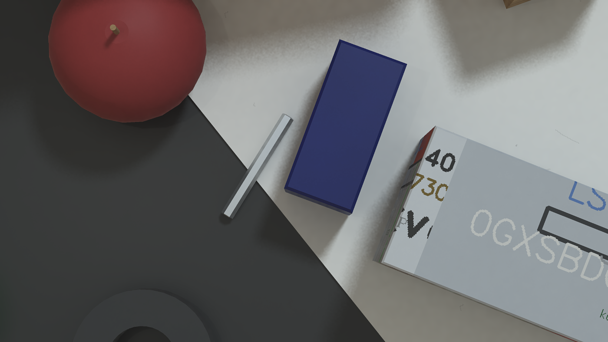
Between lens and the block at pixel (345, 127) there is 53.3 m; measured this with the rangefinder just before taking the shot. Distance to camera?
About 53.3 cm, going by the photo. Is 53.3 m a typo?
